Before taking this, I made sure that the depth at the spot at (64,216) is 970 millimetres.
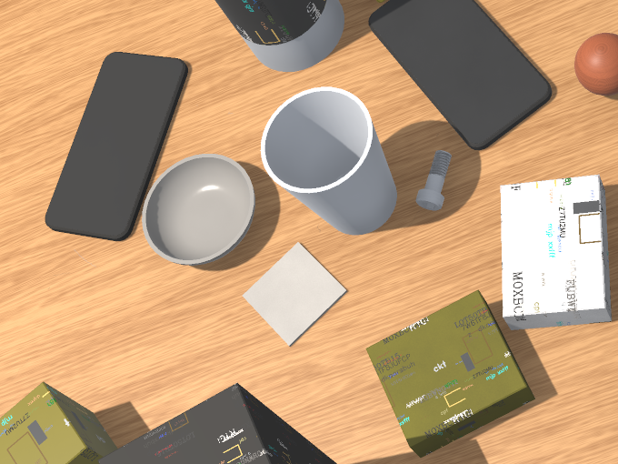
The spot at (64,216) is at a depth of 970 millimetres.
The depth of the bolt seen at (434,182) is 882 millimetres.
